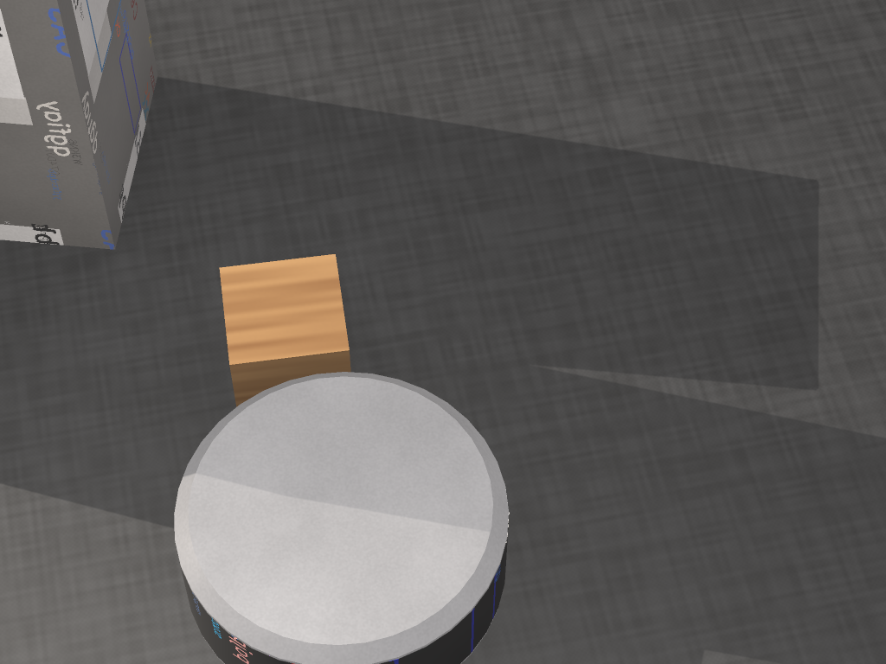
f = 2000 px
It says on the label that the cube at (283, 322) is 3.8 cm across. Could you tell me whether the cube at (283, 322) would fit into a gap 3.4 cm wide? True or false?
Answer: false
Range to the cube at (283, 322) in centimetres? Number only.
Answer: 64.3
